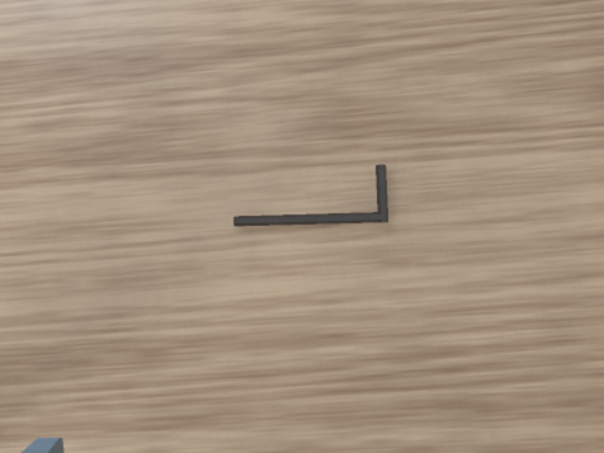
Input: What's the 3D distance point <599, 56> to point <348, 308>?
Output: My estimate is 20 centimetres.
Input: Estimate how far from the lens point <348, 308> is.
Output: Somewhere near 28.8 centimetres.
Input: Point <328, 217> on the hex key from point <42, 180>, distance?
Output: About 16.8 centimetres.
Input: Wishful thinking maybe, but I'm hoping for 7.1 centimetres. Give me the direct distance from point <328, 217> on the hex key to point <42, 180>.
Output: ~16.8 centimetres
